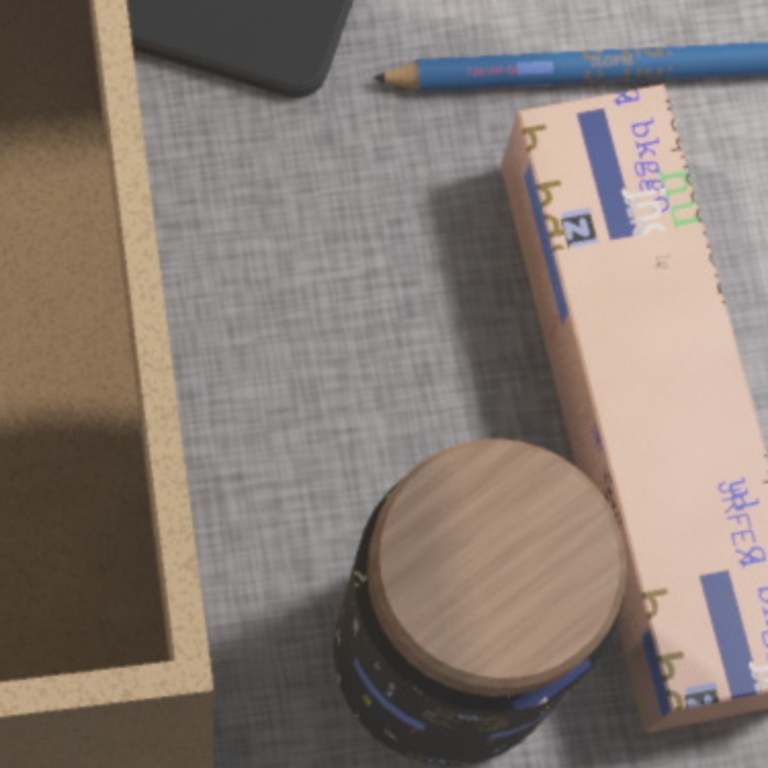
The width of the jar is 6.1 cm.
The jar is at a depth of 46.8 cm.
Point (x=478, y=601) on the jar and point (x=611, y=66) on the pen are 21.5 cm apart.
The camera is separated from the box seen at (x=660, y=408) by 55.6 cm.
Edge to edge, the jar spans 6.1 cm.
